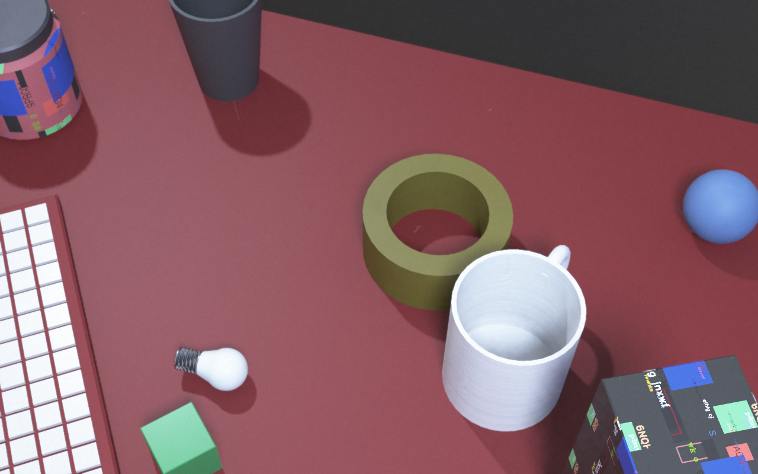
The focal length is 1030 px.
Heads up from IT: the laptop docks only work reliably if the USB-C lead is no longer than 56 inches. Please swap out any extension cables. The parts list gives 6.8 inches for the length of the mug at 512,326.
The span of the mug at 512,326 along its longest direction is 6.8 inches.
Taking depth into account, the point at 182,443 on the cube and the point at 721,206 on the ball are 22.5 inches apart.
